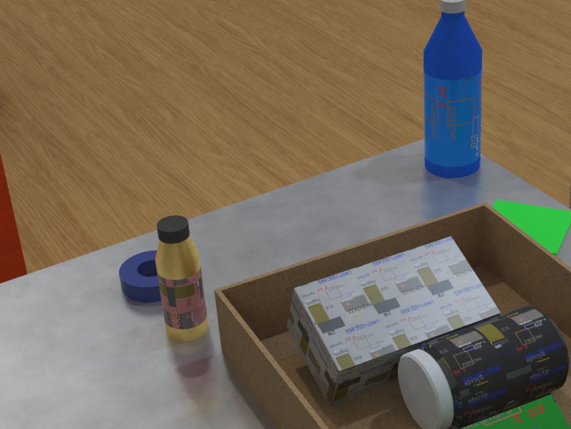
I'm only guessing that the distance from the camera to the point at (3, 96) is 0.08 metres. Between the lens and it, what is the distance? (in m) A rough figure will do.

approximately 3.91 metres

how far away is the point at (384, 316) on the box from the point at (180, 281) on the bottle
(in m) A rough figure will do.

approximately 0.2 metres

